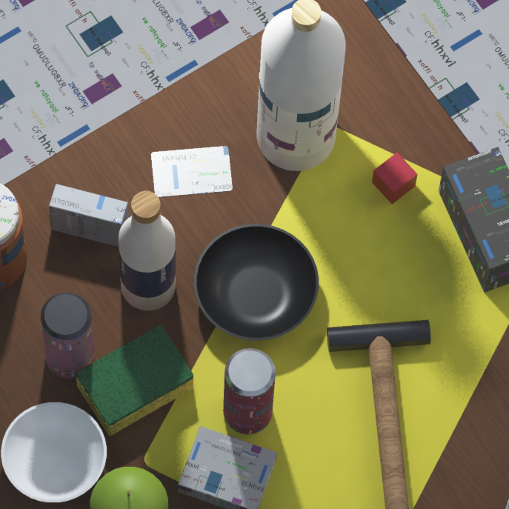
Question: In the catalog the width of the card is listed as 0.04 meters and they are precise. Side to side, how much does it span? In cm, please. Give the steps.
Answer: Physical size = 4.0 cm (your figure)
No estimate is needed, so the answer is 4.0 cm.
